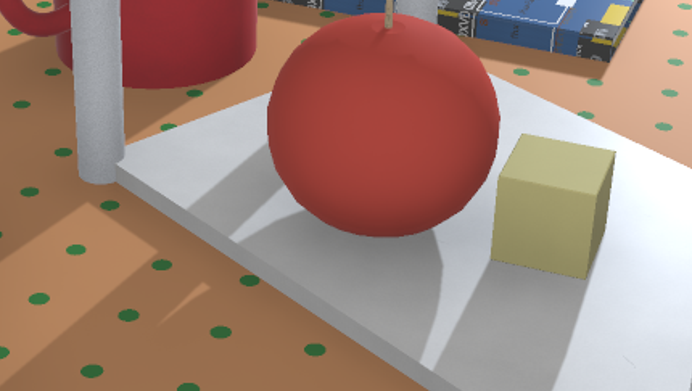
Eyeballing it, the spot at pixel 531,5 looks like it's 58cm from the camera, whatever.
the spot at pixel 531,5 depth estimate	71.6cm
